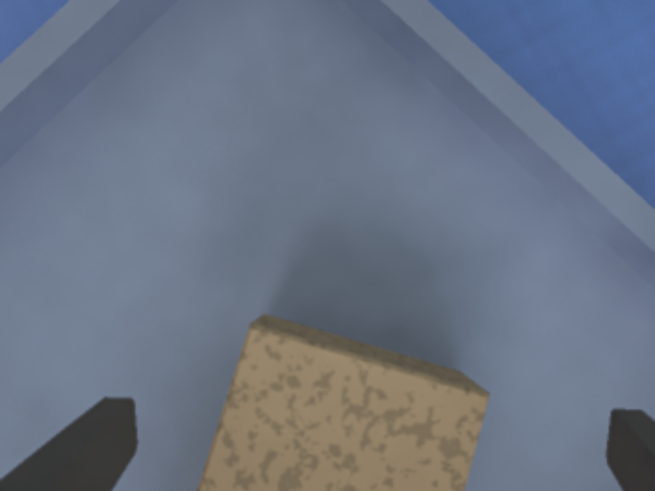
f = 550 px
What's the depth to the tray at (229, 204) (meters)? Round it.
0.14
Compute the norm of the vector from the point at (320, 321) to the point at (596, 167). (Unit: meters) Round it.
0.08
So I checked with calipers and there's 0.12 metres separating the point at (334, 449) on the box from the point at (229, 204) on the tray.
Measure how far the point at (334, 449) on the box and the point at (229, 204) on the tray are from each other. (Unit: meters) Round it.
0.12
